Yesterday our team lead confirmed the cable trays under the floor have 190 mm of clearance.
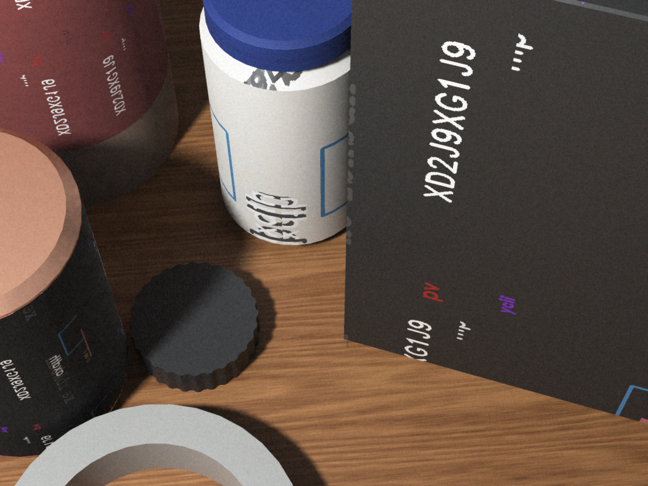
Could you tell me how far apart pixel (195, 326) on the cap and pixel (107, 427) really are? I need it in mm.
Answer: 53 mm
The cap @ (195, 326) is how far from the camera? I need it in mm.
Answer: 450 mm
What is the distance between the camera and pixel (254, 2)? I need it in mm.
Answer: 389 mm
